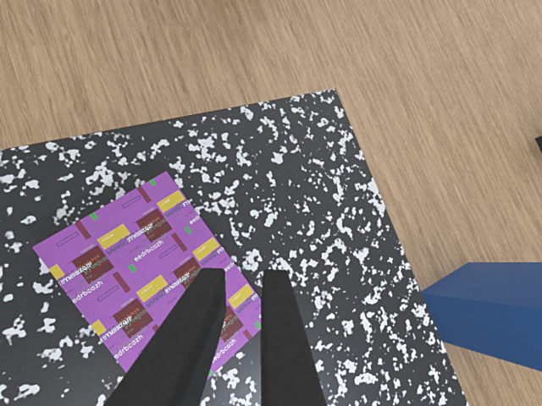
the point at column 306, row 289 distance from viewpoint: 30 centimetres
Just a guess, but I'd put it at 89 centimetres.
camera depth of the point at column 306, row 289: 30 centimetres
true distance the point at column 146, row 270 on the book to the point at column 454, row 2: 258 centimetres
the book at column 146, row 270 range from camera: 24 centimetres
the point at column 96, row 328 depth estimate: 22 centimetres
